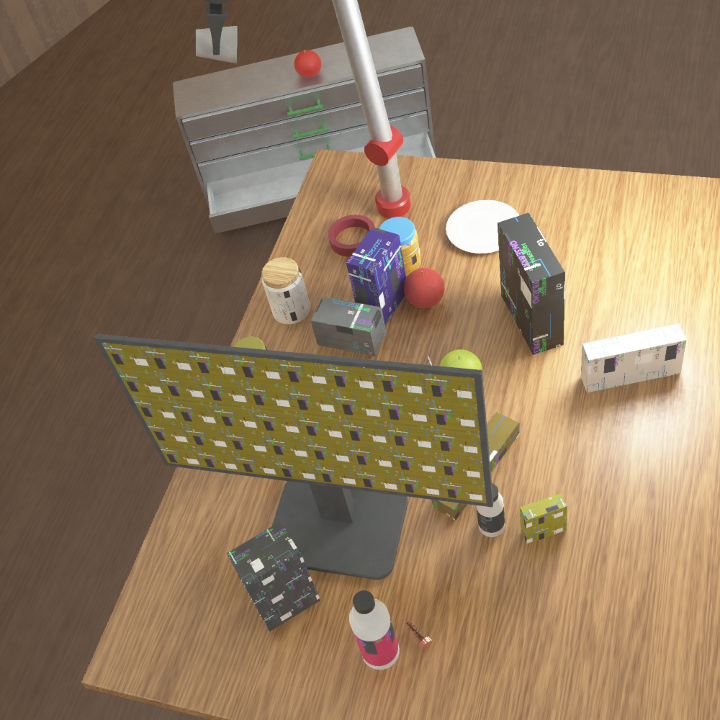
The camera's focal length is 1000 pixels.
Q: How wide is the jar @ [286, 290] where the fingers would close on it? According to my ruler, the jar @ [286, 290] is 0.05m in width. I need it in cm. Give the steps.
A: Actual size ~ 5.0 cm, as given
Answer: 5.0 cm
